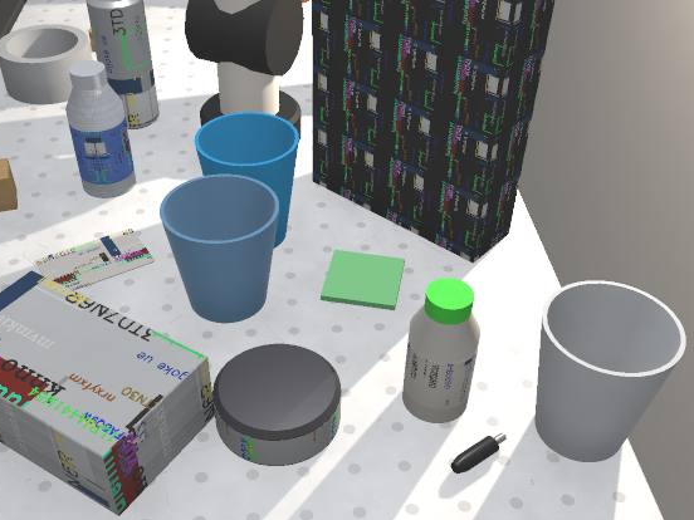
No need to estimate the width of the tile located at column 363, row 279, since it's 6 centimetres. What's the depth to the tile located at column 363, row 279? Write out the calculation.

True size = 6.0 cm (as stated)
Opposite edges: (327, 274), (398, 284)
Size in the image = sqrt((398 - 327)^2 + (284 - 274)^2) = 72 px
Focal length: about 820 px
Depth = focal length * true size / size in the image = 820 * 6.0 / 72 = 68.3 cm
